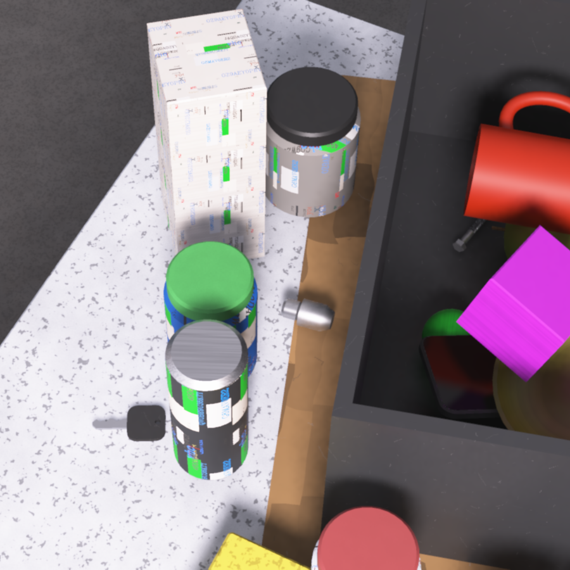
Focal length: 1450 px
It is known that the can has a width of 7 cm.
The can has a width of 7 cm.
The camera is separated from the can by 125 cm.
